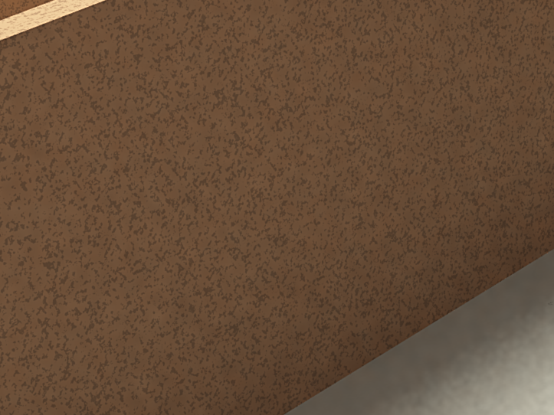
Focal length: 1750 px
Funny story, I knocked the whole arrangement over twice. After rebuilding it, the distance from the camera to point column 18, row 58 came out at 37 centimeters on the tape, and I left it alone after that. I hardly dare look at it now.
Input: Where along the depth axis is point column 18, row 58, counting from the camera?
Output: That's 37 centimeters.
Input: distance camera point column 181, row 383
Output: The depth is 42 centimeters.
